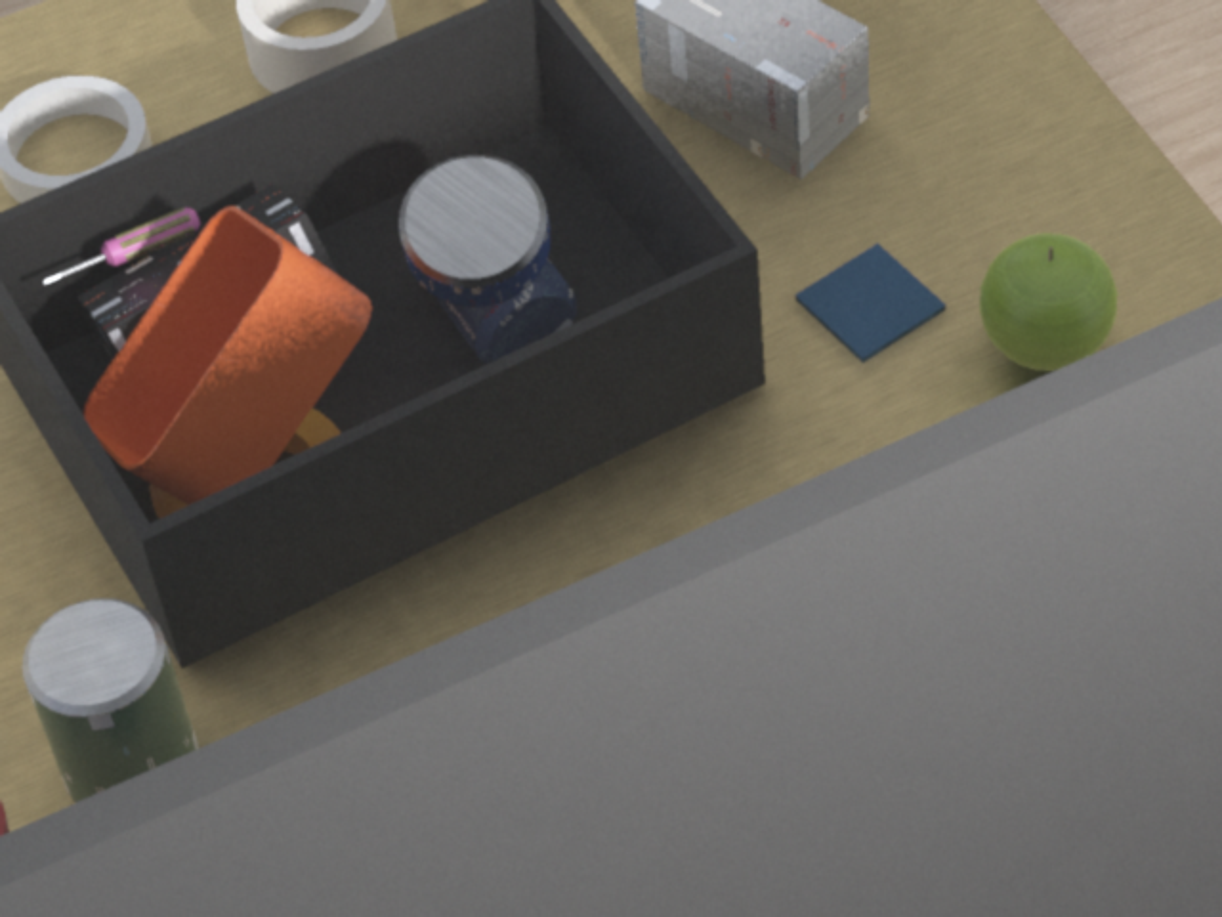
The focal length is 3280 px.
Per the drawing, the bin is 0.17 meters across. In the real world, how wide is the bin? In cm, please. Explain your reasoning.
True size = 17.0 cm, as given
No estimate is needed, so the answer is 17.0 cm.
